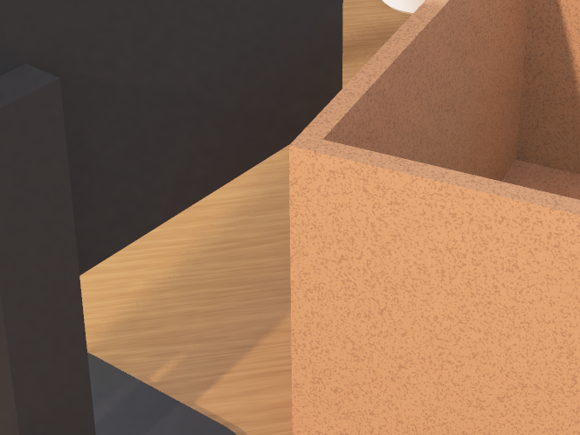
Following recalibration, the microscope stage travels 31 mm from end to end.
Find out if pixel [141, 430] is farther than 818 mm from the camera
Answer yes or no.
Yes.

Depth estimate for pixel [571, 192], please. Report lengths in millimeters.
~1243 mm.

